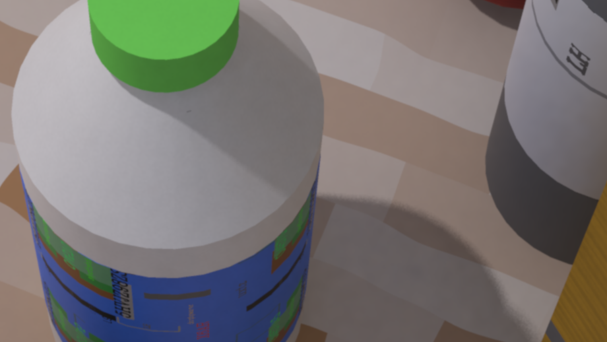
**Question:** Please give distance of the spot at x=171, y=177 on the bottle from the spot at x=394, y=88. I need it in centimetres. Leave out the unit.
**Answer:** 16

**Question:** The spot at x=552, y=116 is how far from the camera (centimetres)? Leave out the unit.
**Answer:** 46.3

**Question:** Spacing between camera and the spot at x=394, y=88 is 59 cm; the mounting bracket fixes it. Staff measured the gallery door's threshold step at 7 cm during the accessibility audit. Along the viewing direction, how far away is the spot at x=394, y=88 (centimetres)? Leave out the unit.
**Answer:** 59

